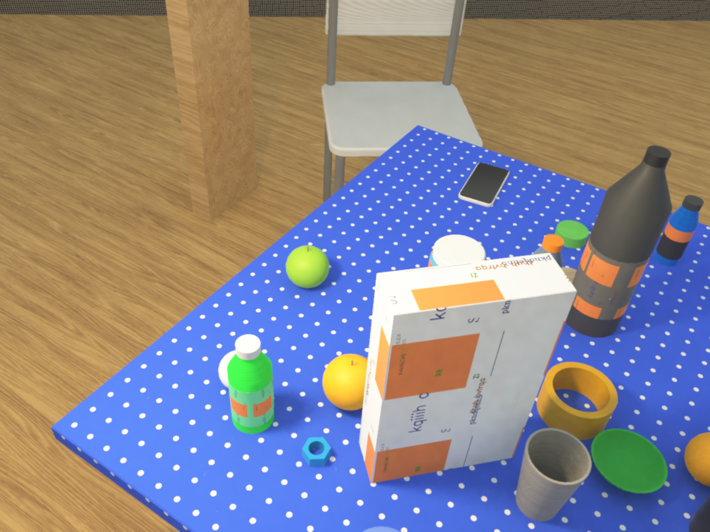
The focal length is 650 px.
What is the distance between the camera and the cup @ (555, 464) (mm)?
803 mm
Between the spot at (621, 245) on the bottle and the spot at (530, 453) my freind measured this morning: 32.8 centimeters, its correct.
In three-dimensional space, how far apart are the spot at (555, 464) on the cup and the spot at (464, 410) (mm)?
145 mm
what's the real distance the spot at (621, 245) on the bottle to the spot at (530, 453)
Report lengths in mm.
328 mm
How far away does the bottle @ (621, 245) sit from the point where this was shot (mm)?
921 mm
